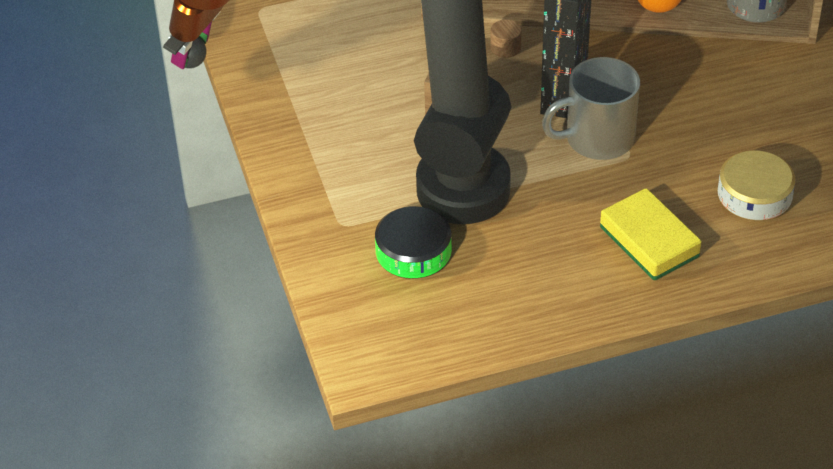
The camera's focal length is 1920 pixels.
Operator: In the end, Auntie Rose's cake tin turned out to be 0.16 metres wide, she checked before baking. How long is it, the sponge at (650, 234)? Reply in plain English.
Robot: My estimate is 0.11 metres.
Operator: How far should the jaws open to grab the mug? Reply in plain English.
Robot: Close to 0.09 metres.
